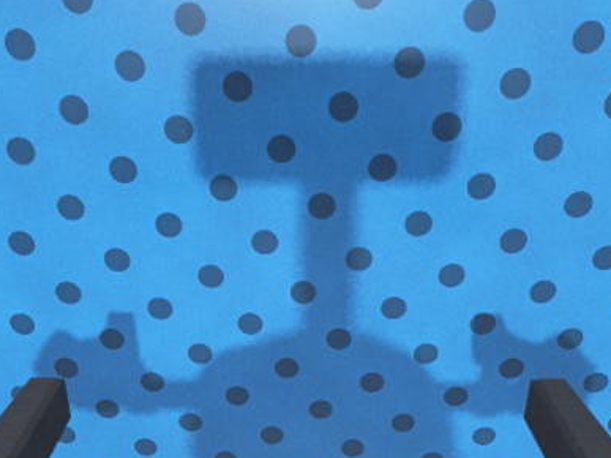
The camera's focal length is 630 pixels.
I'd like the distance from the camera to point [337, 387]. roughly 193 millimeters
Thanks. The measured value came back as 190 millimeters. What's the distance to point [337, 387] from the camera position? 190 millimeters
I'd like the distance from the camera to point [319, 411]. roughly 193 millimeters
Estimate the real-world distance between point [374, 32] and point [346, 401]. roughly 108 millimeters
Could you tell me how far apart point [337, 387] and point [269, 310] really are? roughly 34 millimeters
